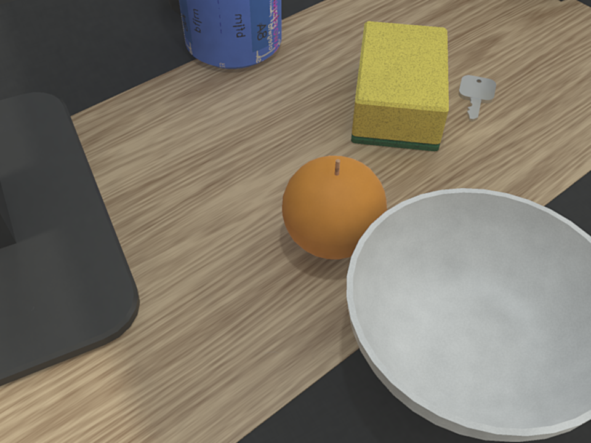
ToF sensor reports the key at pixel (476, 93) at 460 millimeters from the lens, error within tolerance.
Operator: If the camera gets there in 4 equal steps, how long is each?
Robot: 115 millimeters
